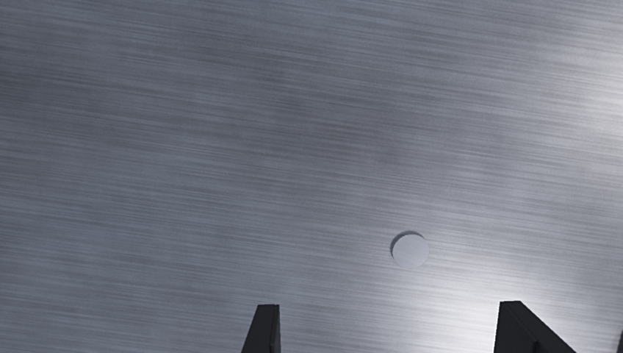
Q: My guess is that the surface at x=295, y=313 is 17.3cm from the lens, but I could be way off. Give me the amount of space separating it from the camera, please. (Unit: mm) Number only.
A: 241
